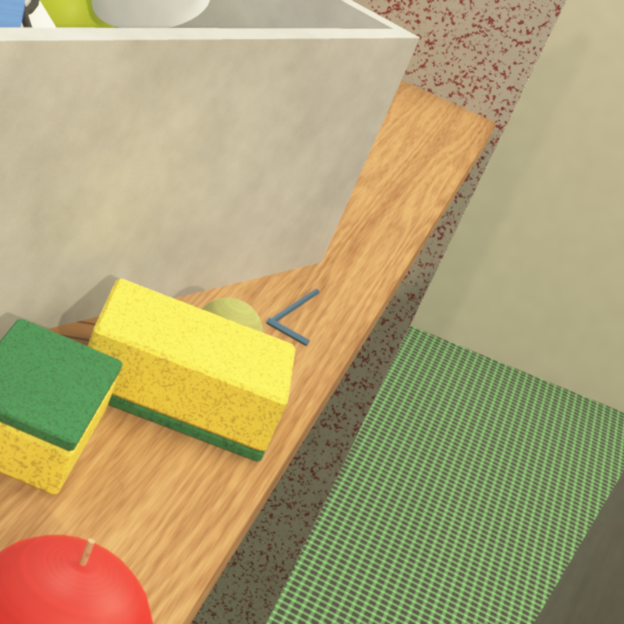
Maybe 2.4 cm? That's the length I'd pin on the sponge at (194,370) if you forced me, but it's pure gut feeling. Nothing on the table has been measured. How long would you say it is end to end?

It's 10.3 cm long.

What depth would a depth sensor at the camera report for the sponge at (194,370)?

70 cm, roughly.

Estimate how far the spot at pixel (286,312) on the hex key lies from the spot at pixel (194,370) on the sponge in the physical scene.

approx 19.2 cm

